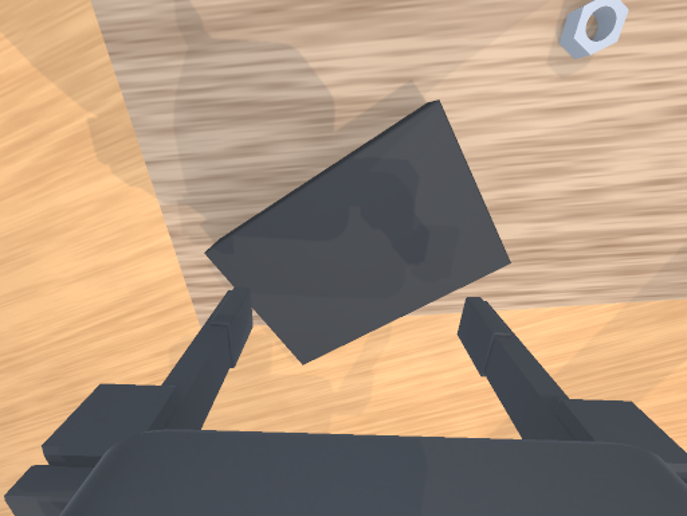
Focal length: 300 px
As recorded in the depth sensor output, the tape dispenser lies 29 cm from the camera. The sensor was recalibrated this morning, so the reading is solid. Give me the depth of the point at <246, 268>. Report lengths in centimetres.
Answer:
16.3 centimeters
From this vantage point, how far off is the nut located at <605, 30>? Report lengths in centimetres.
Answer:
13.3 centimeters
